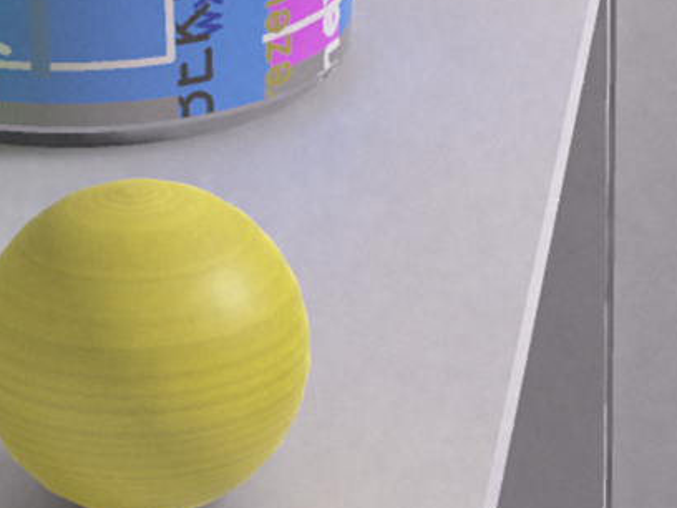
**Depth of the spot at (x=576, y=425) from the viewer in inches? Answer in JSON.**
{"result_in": 30.5}

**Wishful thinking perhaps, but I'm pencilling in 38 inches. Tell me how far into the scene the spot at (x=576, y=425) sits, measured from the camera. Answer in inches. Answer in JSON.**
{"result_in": 30.5}

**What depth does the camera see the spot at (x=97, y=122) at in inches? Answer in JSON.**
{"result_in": 24.8}

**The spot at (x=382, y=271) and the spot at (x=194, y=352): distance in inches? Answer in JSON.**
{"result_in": 4}

